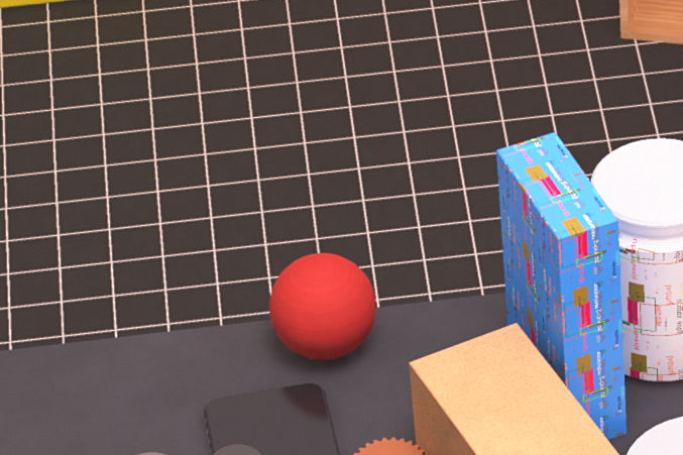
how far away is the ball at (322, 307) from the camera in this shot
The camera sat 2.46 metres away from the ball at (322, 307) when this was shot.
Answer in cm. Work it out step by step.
Depth = 246.0 cm (your figure)
So the depth is 246.0 cm.
